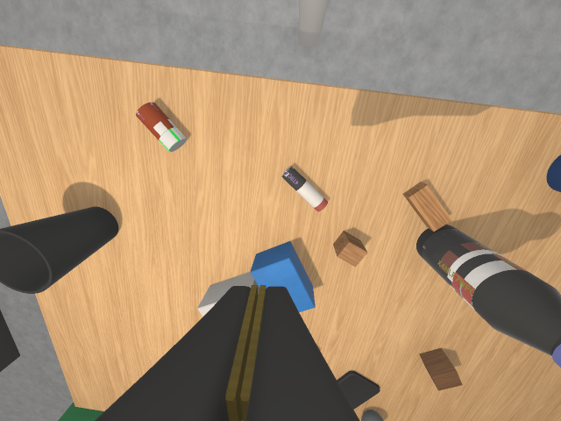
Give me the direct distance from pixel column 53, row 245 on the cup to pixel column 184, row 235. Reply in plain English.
Approximately 132 millimeters.
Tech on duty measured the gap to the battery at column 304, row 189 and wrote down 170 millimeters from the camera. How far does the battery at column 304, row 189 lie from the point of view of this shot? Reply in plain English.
It's 170 millimeters, as stated.
